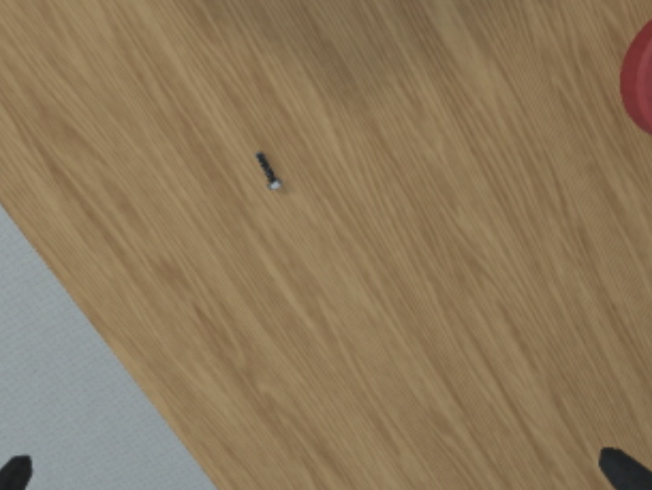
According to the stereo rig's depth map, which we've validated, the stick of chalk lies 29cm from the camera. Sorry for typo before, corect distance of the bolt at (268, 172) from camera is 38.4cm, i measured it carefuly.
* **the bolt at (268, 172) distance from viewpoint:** 38.4cm
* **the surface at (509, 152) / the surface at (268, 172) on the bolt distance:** 16.3cm
